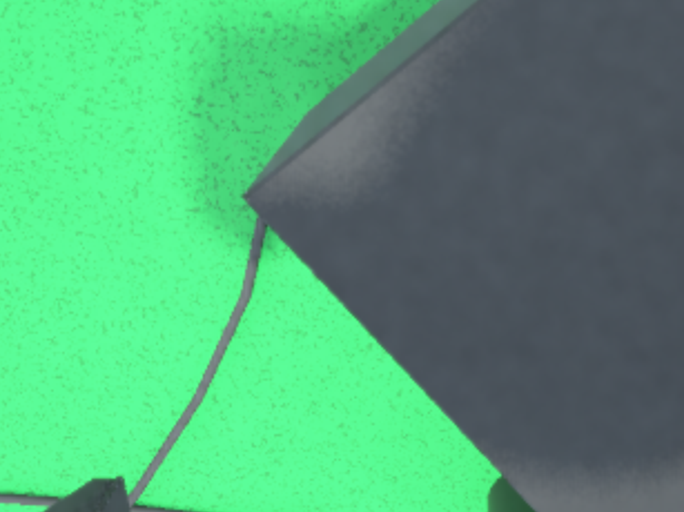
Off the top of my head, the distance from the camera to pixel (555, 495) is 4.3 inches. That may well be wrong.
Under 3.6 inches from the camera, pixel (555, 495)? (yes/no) No
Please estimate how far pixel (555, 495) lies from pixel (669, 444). Around 0.9 inches, point to point.
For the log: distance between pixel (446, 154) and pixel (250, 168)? The distance is about 3.5 inches.
